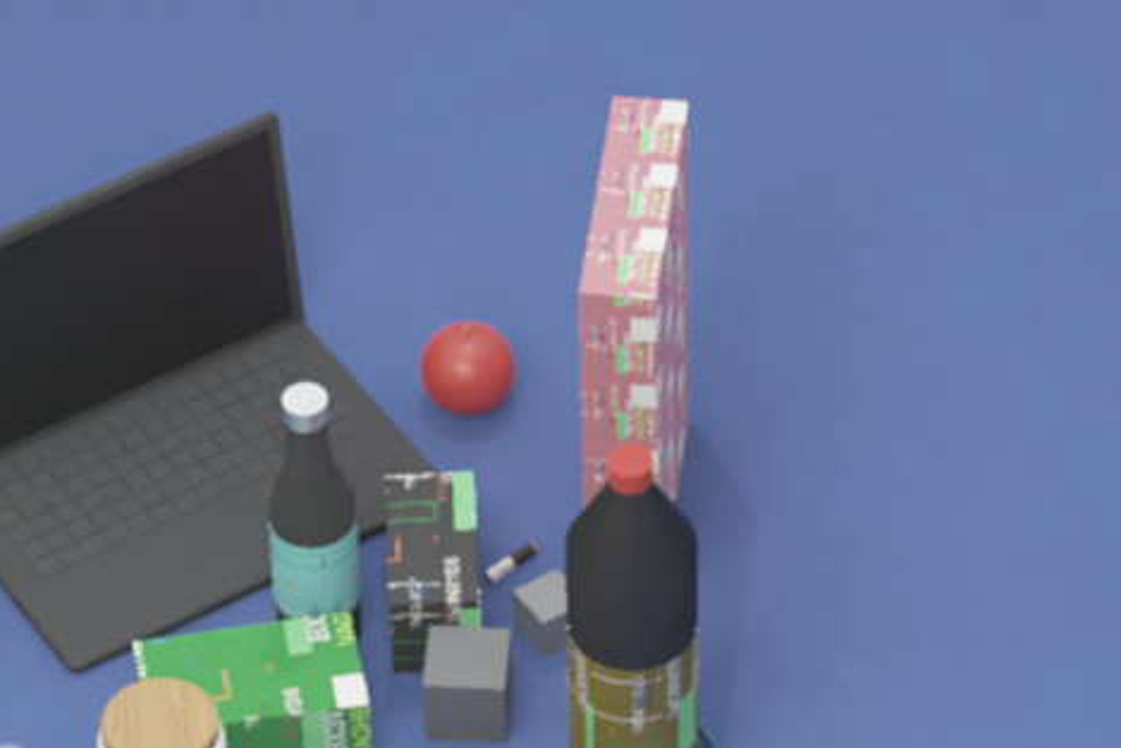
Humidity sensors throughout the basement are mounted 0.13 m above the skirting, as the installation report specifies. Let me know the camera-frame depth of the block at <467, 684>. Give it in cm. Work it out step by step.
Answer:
Physical size ≈ 5.9 cm
Edges: (424, 684), (510, 684)
Size in the image = 510 - 424 = 86 px
Focal length ≈ 6390 px
Depth = focal length * physical size / size in the image = 6390 * 5.9 / 86 = 438.4 cm
